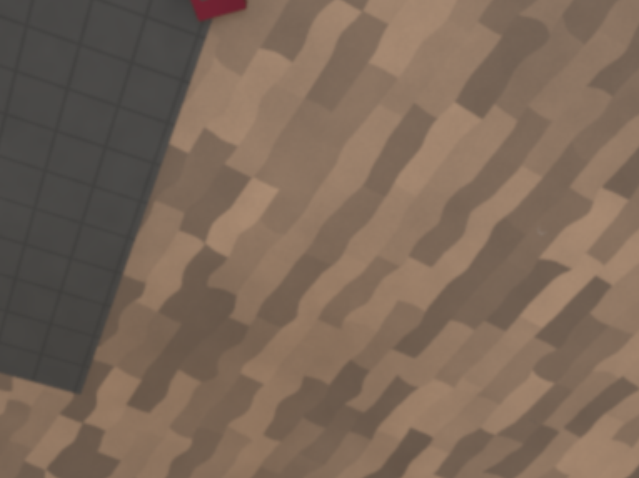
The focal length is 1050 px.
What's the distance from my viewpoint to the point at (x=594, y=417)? About 33.6 cm from the camera.
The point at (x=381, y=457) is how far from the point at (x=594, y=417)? About 7.1 cm.
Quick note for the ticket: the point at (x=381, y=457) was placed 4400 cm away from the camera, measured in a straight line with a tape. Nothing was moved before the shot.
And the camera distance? About 34.8 cm, going by the photo. Is 4400 cm a typo?
